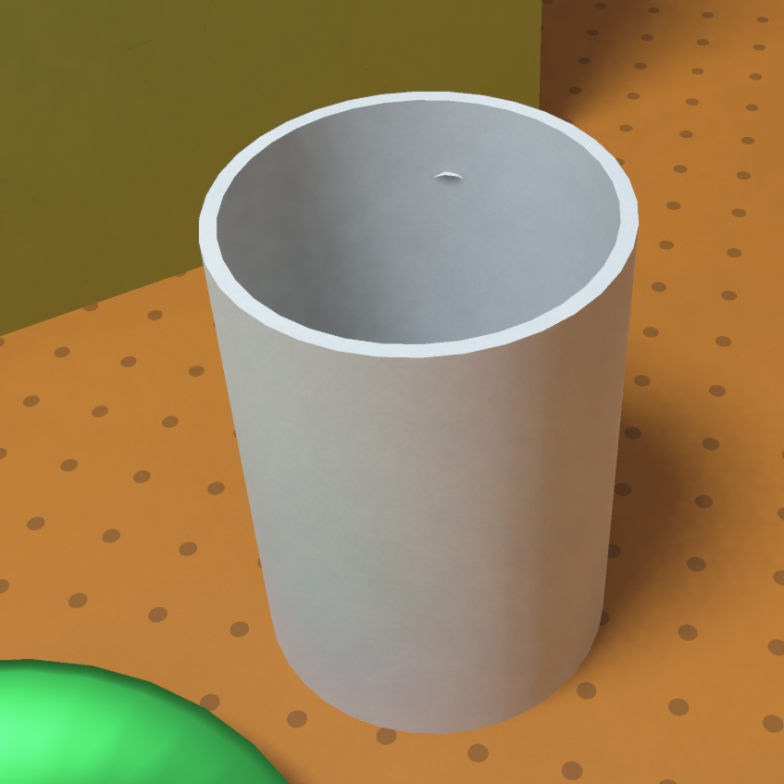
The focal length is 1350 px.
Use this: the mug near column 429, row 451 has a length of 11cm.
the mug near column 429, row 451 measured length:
11cm.
